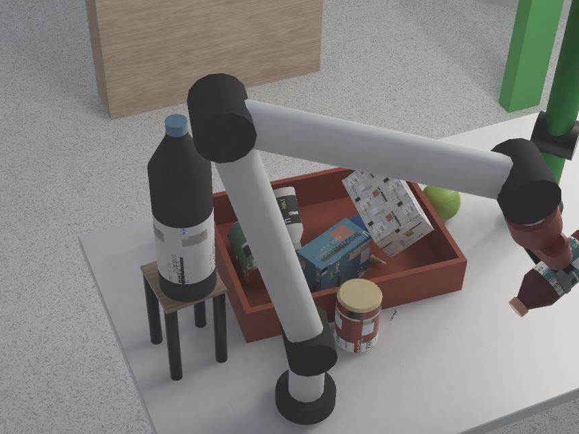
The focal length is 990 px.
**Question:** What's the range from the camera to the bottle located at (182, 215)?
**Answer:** 1374 mm

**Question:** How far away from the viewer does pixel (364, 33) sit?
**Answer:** 3849 mm

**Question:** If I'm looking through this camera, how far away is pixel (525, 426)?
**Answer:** 2527 mm

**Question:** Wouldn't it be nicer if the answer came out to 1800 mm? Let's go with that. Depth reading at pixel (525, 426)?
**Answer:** 2527 mm

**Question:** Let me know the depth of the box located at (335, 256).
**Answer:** 1680 mm

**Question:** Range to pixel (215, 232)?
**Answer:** 1751 mm

